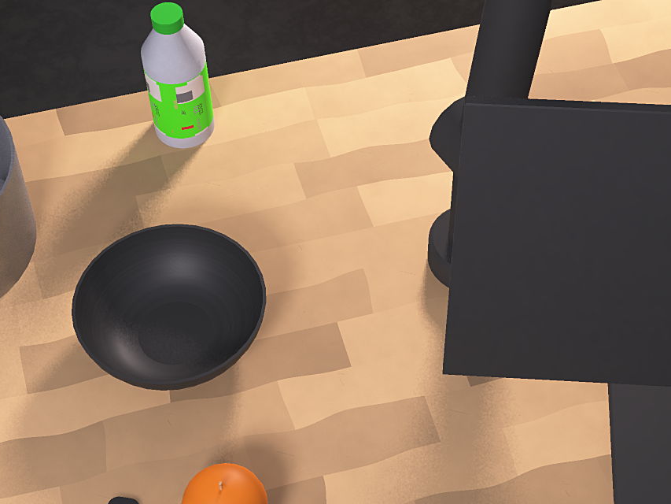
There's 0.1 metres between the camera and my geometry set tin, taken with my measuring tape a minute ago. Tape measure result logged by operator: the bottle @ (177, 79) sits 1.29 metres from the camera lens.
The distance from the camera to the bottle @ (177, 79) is 1.29 metres.
